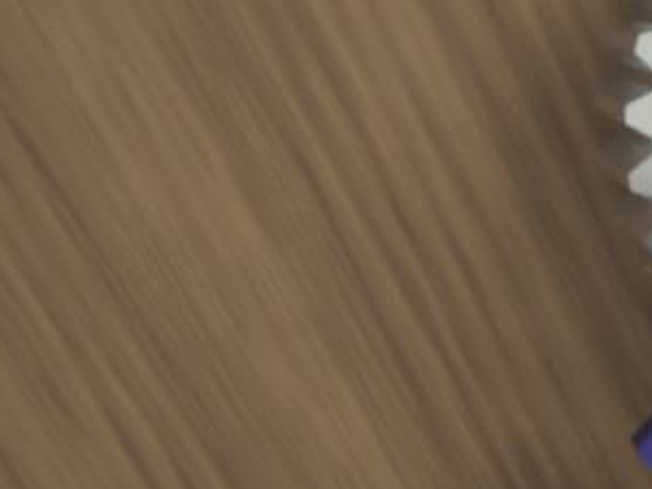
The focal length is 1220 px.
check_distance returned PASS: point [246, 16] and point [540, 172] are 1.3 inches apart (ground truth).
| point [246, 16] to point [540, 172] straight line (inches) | 1.3 |
